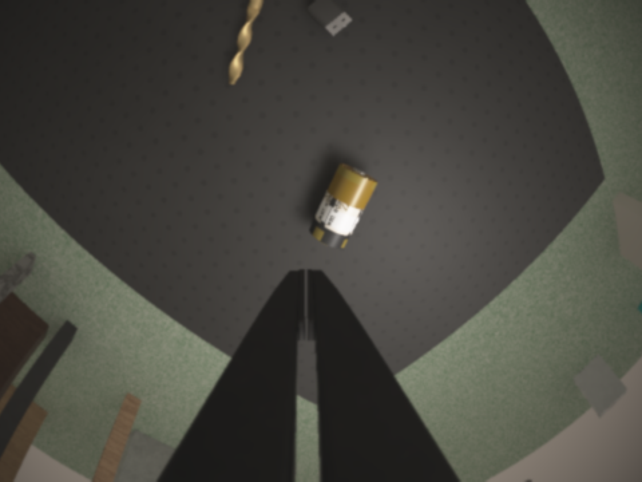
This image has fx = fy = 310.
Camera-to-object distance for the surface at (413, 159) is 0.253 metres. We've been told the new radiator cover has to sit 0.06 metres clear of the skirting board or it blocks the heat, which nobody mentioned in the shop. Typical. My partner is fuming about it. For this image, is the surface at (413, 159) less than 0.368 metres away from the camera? Yes.
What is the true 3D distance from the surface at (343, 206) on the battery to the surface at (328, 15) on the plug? ~0.149 metres.
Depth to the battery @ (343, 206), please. ~0.231 metres.
